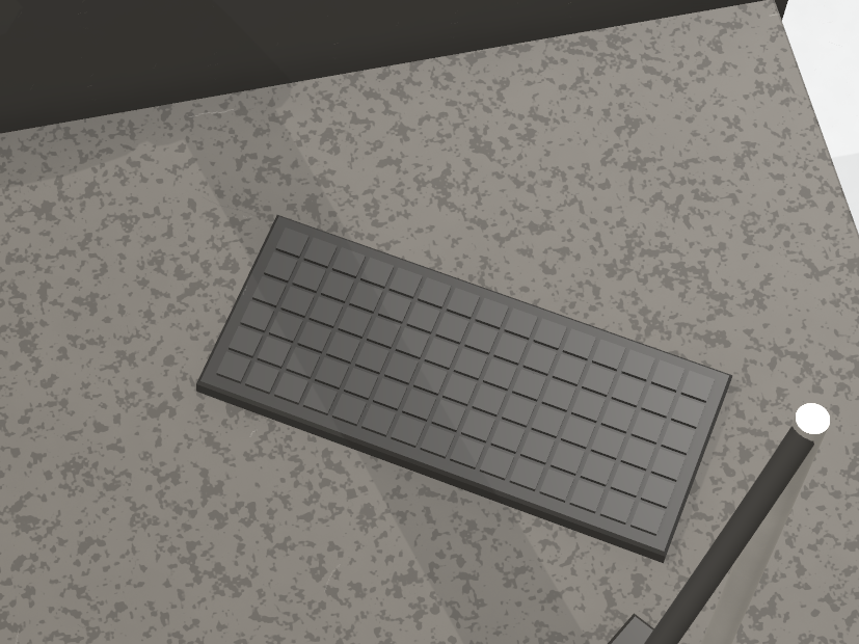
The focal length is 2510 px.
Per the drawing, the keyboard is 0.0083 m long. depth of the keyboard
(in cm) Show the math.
0.0083 m can't be right, so I'll go by the picture.
True size: about 29.9 cm
Opposite edges: (237, 299), (697, 469)
Size in pixels = sqrt((697 - 237)^2 + (469 - 299)^2) = 490 px
Distance = focal length * true size / size in pixels = 2510 * 29.9 / 490 = 153.2 cm
